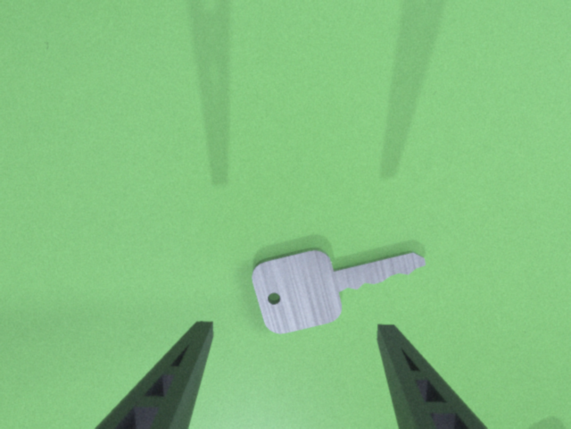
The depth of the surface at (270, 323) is 164 millimetres.
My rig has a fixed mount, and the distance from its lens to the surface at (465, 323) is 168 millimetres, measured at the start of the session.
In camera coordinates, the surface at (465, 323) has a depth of 168 millimetres.
